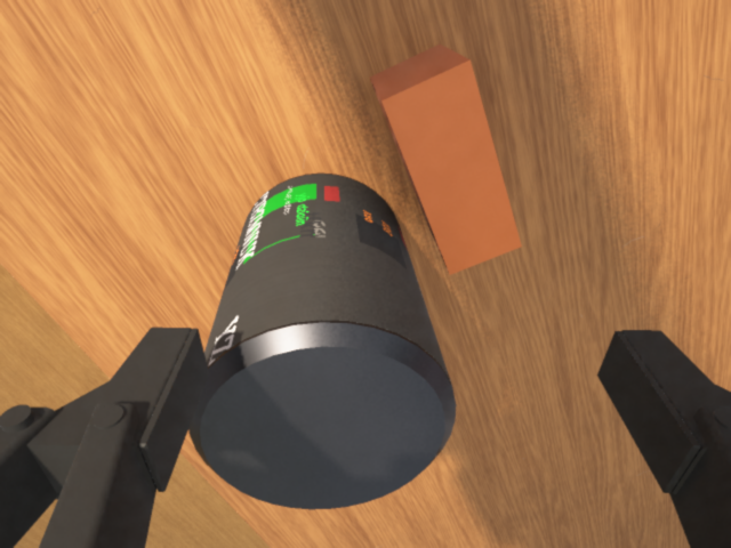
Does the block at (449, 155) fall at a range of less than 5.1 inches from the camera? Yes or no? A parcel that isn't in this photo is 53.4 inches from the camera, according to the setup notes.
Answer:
No
